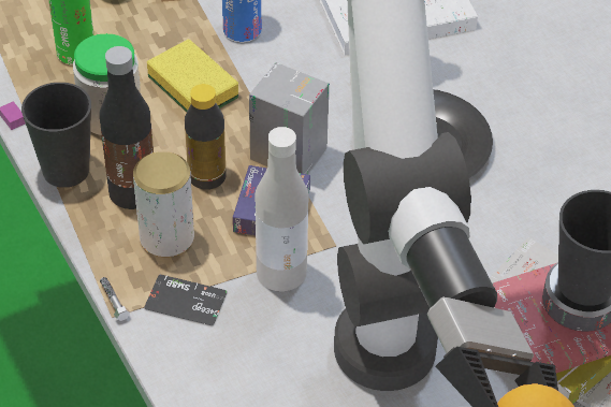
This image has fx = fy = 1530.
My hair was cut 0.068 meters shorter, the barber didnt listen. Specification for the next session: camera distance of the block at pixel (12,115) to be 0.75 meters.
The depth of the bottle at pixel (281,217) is 1.7 meters.
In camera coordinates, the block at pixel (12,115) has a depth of 1.97 meters.
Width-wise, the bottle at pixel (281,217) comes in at 0.06 meters.
